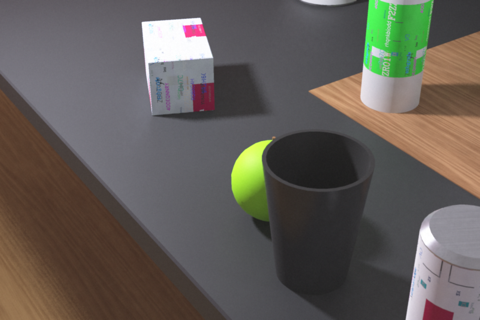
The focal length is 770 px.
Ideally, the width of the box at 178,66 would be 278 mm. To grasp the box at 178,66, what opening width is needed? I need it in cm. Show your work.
Depth ≈ 74.7 cm
Edge pixels: (146, 69), (213, 63)
Size in pixels = √((213 − 146)² + (69 − 63)²) = 67 px
Real size = depth × size in pixels ÷ focal length = 74.7 × 67 ÷ 770 = 6.5 cm
